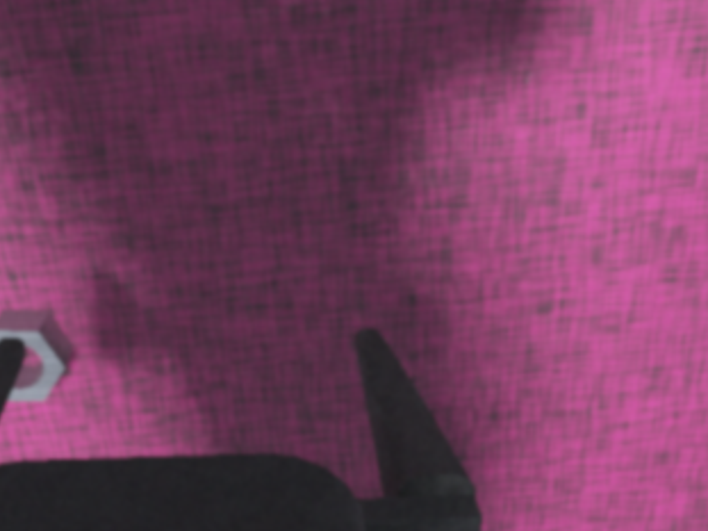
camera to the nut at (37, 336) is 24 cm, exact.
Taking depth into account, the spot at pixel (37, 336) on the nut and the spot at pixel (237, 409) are 7 cm apart.
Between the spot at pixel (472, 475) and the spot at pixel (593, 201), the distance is 11 cm.
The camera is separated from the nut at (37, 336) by 24 cm.
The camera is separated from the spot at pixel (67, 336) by 26 cm.
